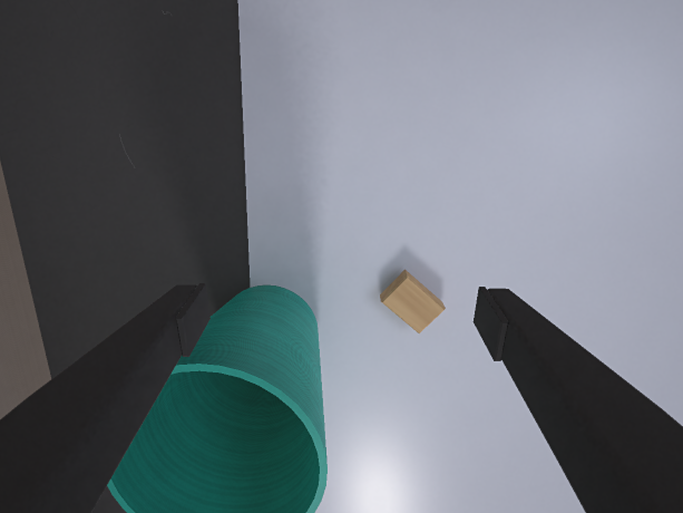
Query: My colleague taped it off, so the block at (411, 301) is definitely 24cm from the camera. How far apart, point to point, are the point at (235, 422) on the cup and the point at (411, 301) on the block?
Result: Straight line: 11.9cm.
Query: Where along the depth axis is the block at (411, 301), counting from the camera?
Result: According to the information above, 24cm.
